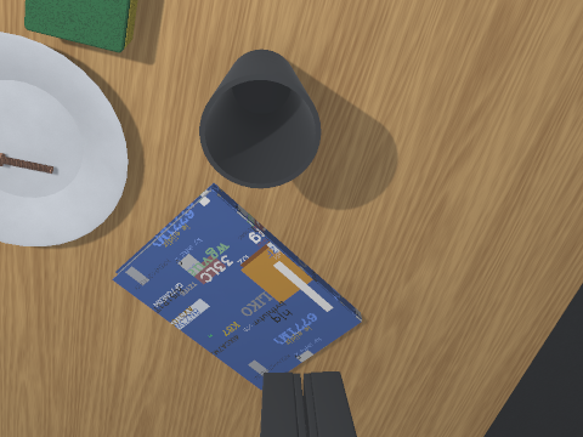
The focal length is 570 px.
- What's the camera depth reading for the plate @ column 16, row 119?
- 15.2 inches.
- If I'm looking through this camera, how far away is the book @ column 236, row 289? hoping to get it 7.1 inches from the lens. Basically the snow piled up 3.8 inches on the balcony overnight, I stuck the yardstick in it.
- 18 inches.
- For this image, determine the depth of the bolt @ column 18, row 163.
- 15.6 inches.
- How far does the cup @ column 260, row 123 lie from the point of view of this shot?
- 15 inches.
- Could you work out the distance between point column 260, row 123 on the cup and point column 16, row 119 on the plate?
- 6.8 inches.
